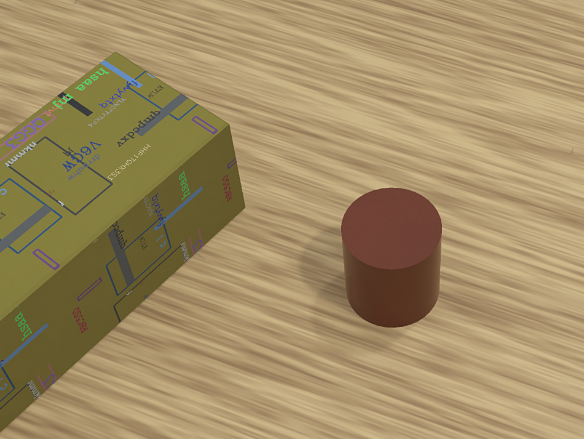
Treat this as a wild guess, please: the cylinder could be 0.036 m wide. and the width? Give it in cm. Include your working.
Distance ≈ 29.1 cm
Endpoints: (343, 257), (440, 257)
Size in pixels = 440 - 343 = 97 px
Focal length ≈ 1120 px
True size = distance · size in pixels / focal length = 29.1 · 97 / 1120 = 2.5 cm
